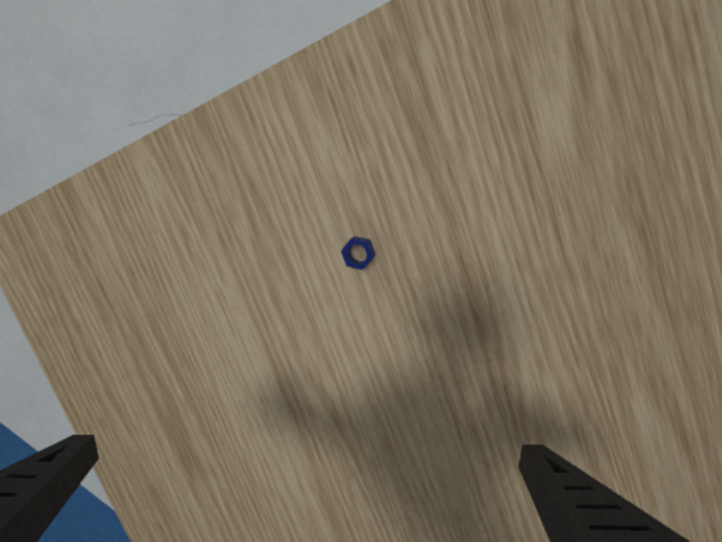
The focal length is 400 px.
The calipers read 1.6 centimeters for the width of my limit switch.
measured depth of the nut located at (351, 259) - 18 centimeters
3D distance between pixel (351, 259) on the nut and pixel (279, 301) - 4.6 centimeters
